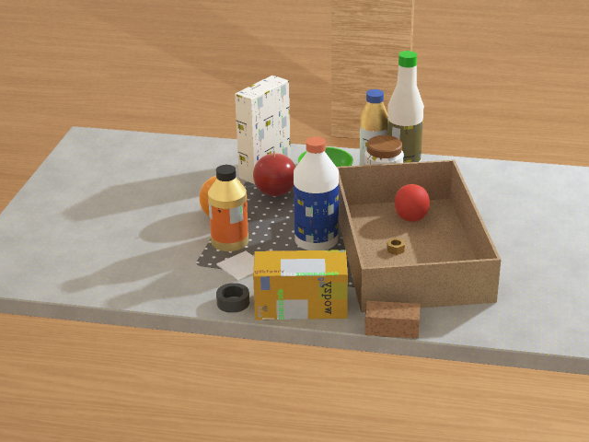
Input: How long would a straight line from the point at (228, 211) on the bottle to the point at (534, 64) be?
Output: 10.4 ft
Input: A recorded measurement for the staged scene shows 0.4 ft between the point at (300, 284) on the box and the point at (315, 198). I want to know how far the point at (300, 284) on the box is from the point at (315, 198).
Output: 0.4 ft
